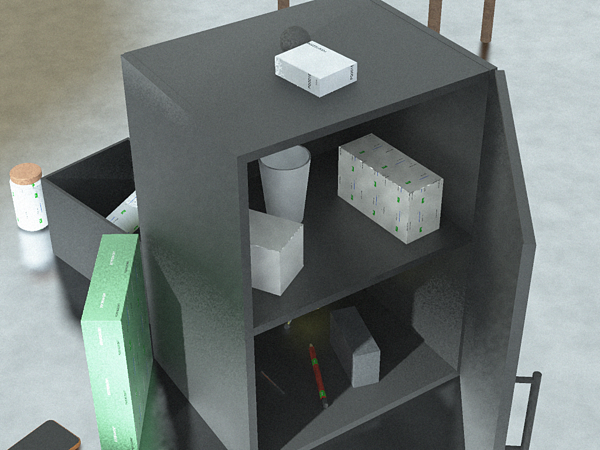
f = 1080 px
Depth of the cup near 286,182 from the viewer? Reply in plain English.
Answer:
Close to 5.1 feet.
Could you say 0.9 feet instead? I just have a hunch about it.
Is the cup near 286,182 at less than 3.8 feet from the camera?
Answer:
no
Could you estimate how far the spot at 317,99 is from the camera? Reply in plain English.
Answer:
I'd estimate 4.5 feet.
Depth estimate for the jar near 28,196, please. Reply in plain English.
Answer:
It's 6.8 feet away.
